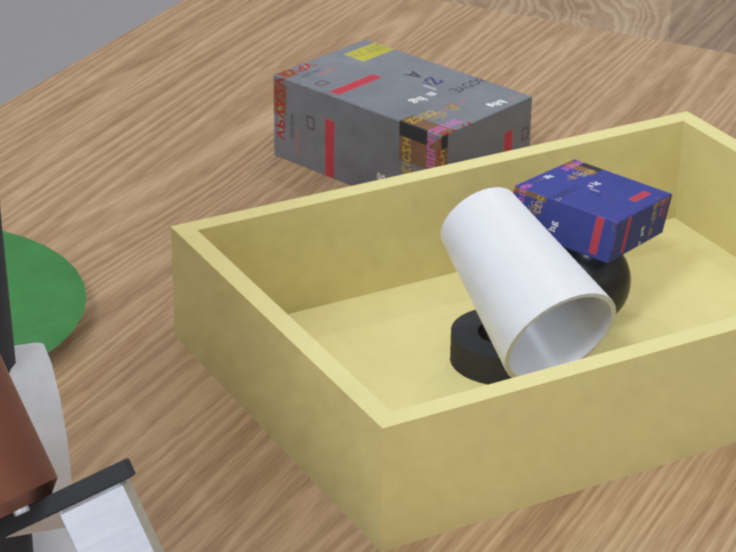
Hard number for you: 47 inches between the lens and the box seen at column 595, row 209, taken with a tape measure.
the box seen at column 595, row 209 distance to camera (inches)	47
